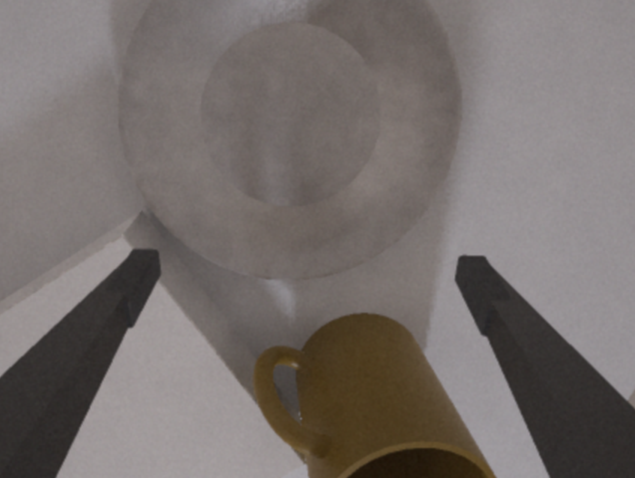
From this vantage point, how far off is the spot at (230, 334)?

about 284 mm

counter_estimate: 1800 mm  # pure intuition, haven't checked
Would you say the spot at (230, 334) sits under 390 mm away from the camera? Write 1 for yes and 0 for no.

1

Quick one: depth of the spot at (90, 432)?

about 258 mm

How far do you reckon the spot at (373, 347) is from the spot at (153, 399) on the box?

about 119 mm

